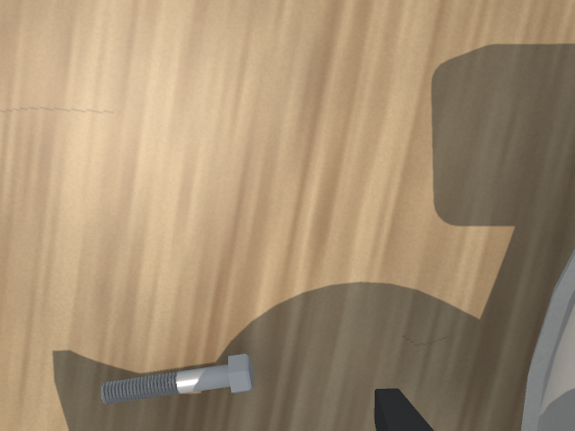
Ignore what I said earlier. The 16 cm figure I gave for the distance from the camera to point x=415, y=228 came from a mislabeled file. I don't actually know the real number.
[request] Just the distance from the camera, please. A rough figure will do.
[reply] 14 cm
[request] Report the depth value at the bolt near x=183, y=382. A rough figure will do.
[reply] 14 cm
